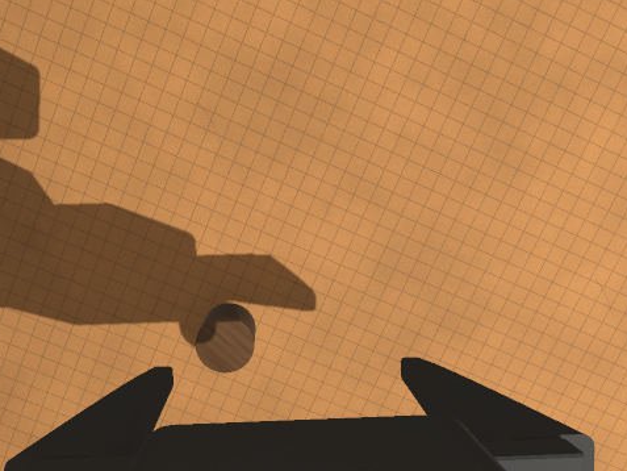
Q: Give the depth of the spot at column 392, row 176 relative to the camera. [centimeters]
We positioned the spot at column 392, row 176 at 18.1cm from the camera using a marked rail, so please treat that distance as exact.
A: 18.1cm
